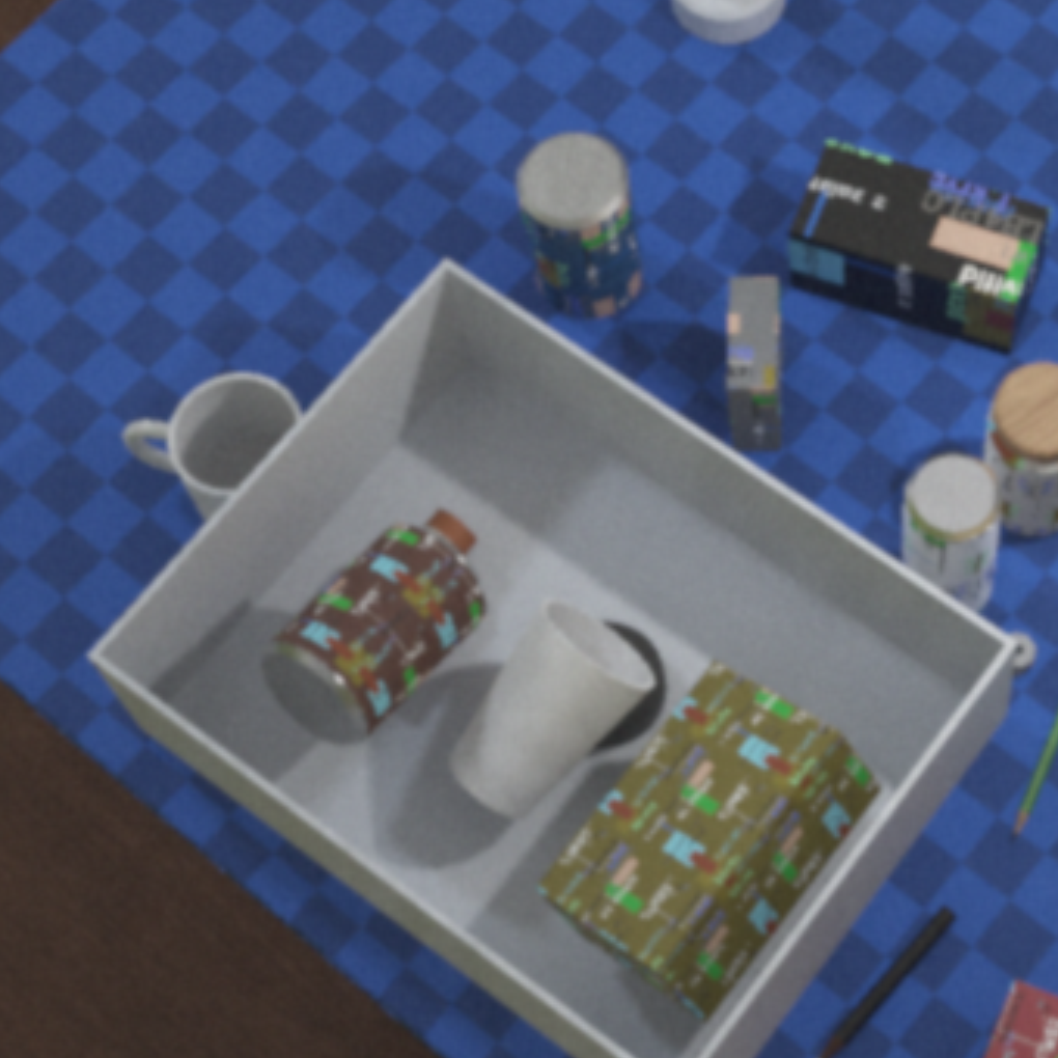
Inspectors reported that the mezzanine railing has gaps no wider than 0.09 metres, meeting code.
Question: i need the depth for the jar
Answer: 1.51 metres

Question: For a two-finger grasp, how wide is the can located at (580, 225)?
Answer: 0.06 metres

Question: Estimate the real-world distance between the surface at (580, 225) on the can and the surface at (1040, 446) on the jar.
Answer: 0.3 metres

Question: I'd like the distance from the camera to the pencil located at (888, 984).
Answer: 1.49 metres

